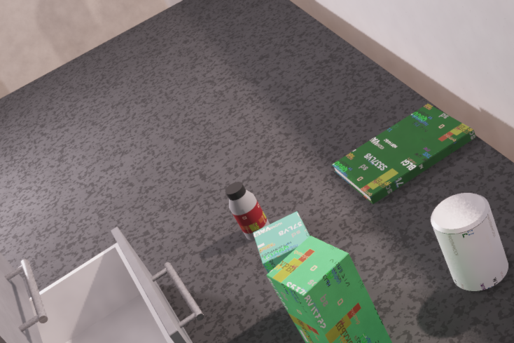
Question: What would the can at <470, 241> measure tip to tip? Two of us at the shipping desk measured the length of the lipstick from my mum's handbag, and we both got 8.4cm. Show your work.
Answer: Depth: about 99.5 cm
Endpoints: (454, 195), (485, 289)
Size in the image = sqrt((485 - 454)^2 + (289 - 195)^2) = 99 px
Focal length: about 790 px
Physical size = depth * size in the image / focal length = 99.5 * 99 / 790 = 12.5 cm
